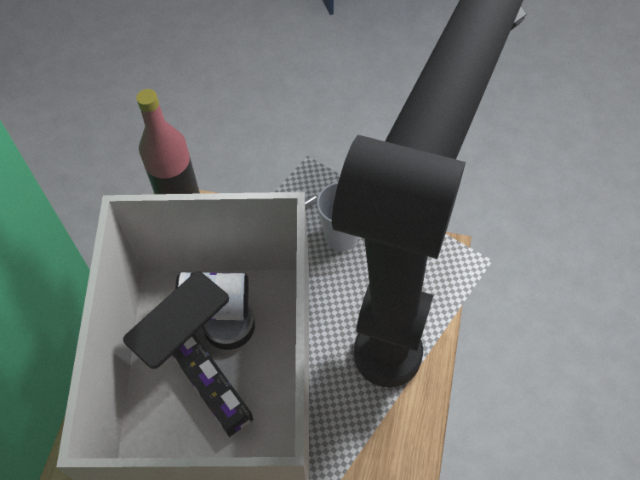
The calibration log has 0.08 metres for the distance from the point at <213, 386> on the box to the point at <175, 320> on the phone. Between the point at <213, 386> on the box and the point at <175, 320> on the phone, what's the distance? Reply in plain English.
I get 0.08 metres.
